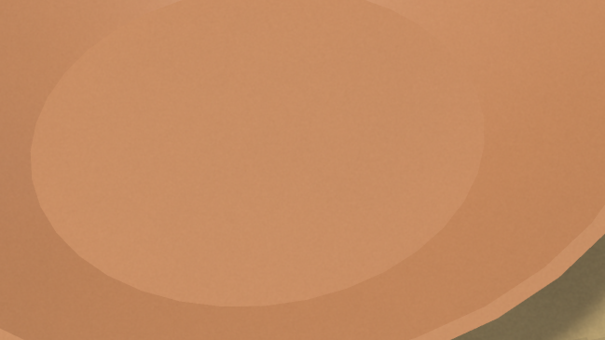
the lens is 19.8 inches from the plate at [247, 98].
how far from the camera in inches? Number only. 19.8
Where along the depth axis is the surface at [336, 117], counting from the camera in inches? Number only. 19.5
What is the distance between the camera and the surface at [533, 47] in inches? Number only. 19.6
